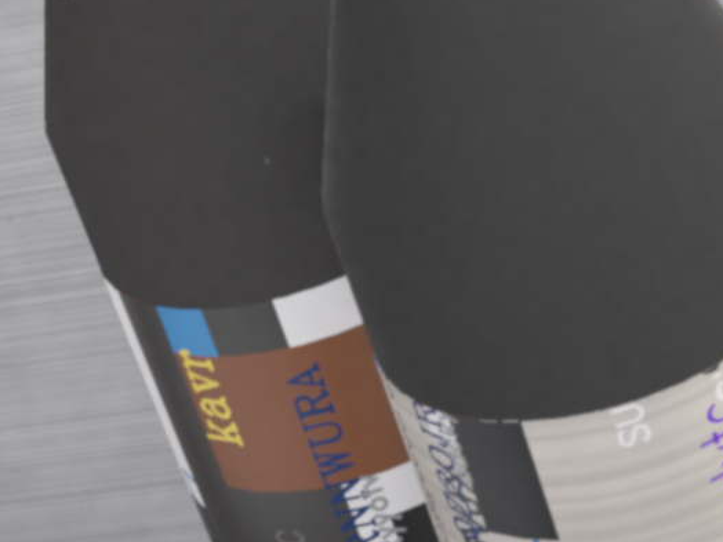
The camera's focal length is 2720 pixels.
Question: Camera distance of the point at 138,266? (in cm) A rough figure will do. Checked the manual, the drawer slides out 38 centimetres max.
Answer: About 39 centimetres

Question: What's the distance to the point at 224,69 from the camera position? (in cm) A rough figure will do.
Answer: About 37 centimetres

